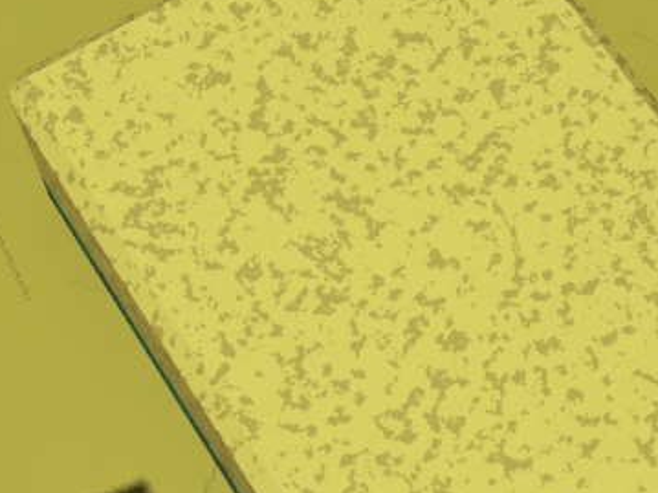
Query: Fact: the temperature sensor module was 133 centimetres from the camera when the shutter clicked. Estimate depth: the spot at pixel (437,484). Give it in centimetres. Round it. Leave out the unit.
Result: 20
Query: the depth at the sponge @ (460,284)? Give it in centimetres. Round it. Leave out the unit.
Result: 21
